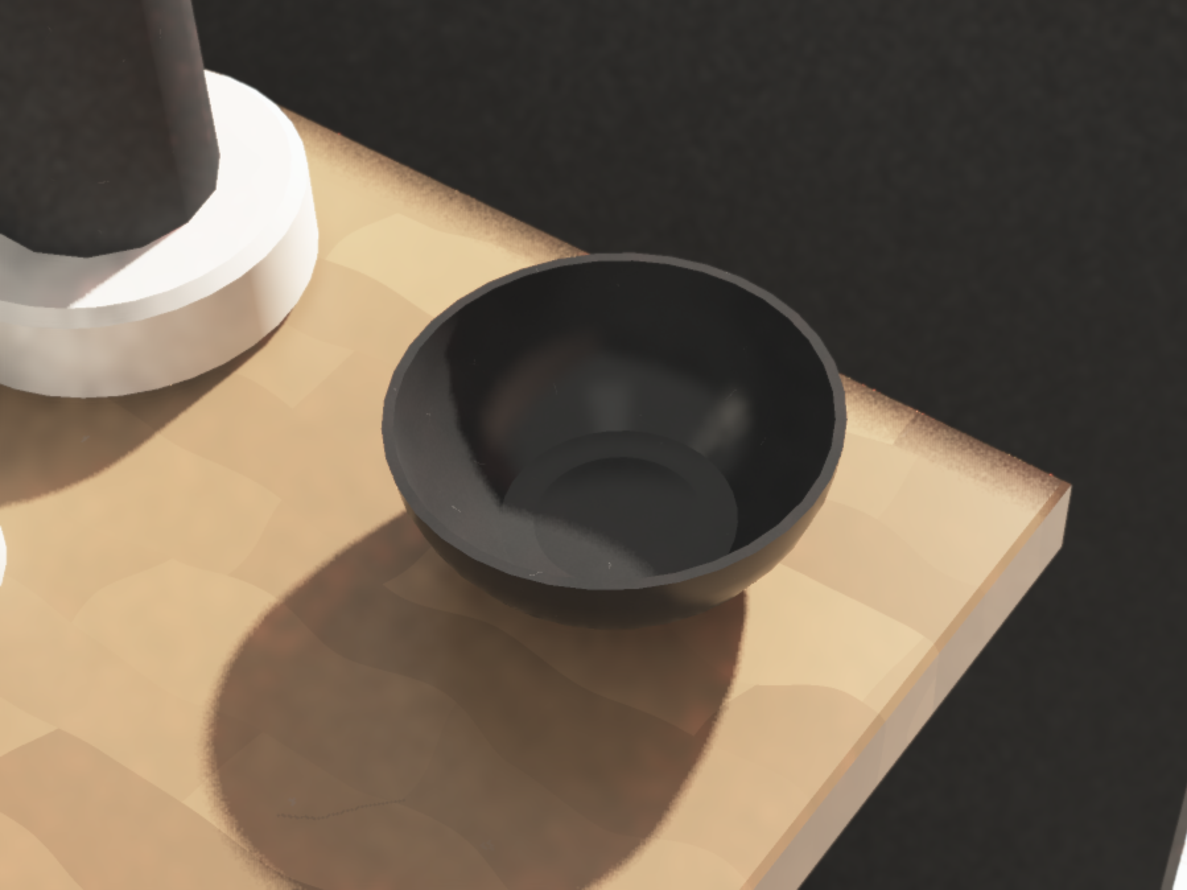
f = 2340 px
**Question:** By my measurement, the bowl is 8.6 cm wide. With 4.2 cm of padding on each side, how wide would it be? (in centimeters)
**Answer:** 17 cm

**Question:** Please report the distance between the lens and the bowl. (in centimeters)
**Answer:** About 48.1 cm

